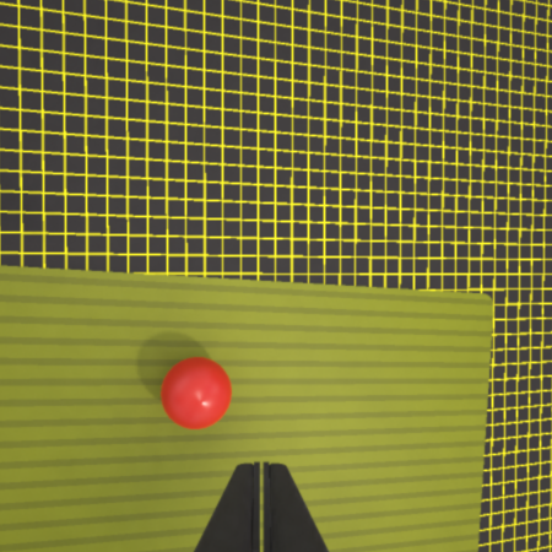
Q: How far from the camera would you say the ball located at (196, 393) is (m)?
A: 0.236m.
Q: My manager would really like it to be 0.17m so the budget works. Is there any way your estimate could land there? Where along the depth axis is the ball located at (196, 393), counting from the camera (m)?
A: 0.236m.
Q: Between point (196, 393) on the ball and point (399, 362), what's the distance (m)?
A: 0.16m.
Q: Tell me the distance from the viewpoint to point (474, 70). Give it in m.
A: 0.338m.
